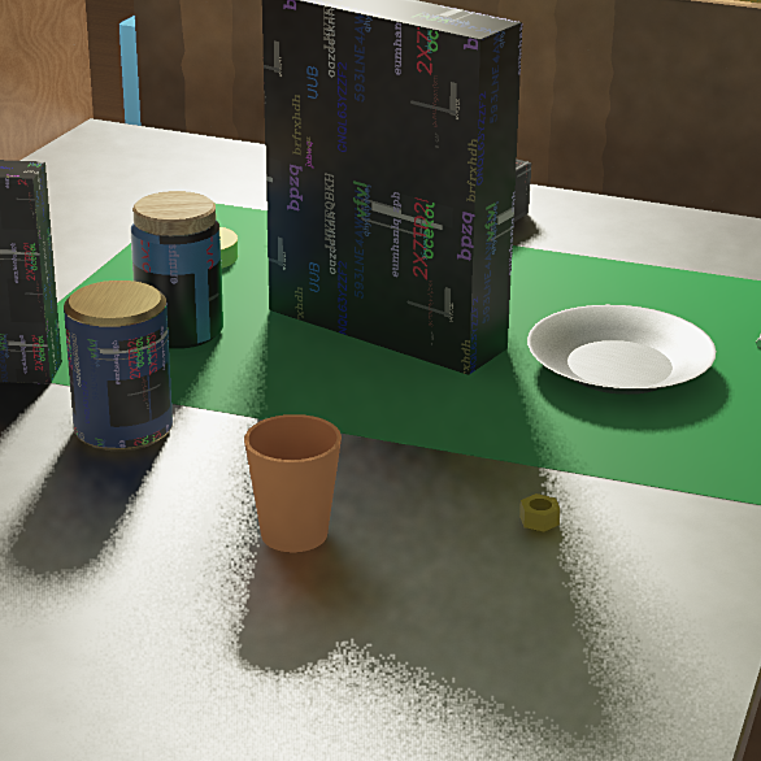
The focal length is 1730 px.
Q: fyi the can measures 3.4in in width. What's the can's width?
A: 3.4in wide.
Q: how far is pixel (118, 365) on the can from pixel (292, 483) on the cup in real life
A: It comes to 9.1in.
